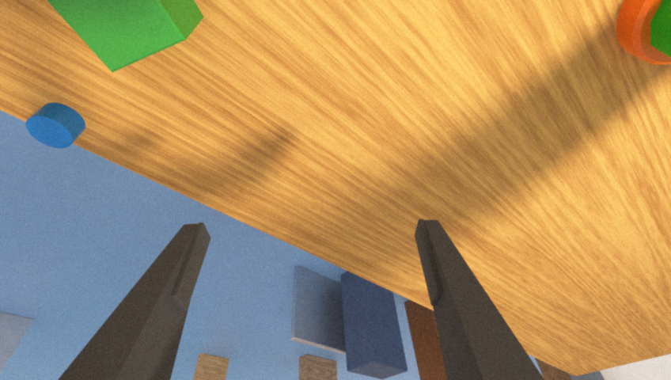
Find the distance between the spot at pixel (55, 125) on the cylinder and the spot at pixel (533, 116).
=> A string stretched from the spot at pixel (55, 125) on the cylinder to the spot at pixel (533, 116) would measure 0.409 meters.
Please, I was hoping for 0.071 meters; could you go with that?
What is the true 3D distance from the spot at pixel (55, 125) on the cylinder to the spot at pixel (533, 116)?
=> As the crow flies, the spot at pixel (55, 125) on the cylinder to the spot at pixel (533, 116) is 0.409 meters.
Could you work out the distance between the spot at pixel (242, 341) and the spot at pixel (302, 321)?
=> A string stretched from the spot at pixel (242, 341) to the spot at pixel (302, 321) would measure 1.219 meters.
